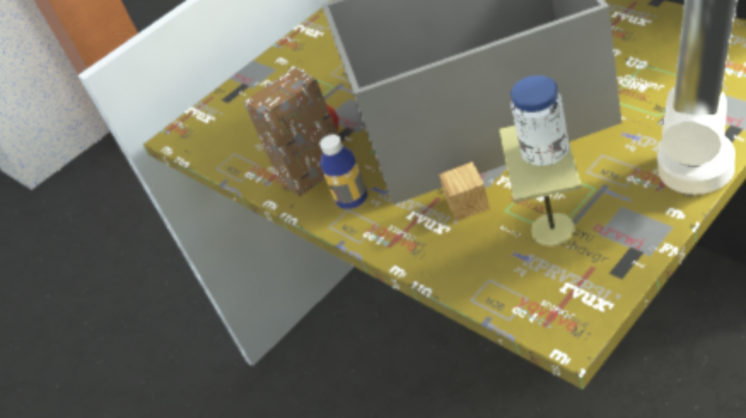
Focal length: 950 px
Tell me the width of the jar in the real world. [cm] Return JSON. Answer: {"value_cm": 5.7}
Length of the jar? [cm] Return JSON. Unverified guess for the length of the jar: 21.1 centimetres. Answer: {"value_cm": 11.6}
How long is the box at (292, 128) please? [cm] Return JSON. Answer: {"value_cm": 18}
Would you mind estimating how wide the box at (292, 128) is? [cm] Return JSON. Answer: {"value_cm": 11}
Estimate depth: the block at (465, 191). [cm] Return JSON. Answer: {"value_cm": 137.3}
